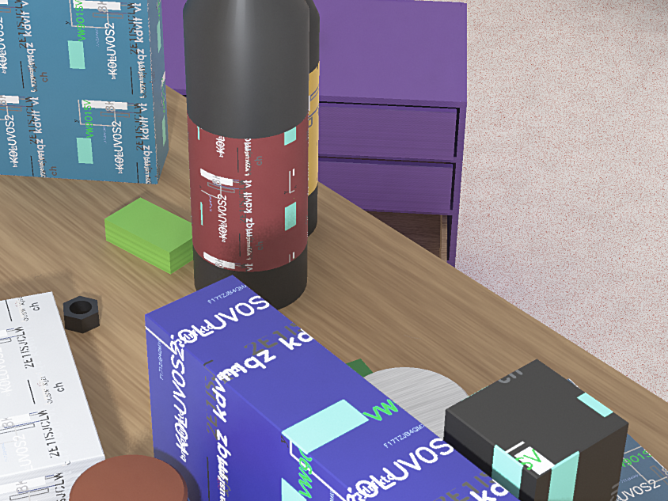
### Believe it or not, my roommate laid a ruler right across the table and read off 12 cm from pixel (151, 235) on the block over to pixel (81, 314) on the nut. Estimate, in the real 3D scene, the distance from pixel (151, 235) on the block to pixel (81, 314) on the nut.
The vector from pixel (151, 235) on the block to pixel (81, 314) on the nut has a length of 12 cm.

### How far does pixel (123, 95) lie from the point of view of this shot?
The camera is separated from pixel (123, 95) by 151.4 cm.

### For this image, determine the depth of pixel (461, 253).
The z-distance from the camera to pixel (461, 253) is 328.5 cm.

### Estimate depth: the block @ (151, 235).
The camera sees the block @ (151, 235) at a depth of 145.7 cm.

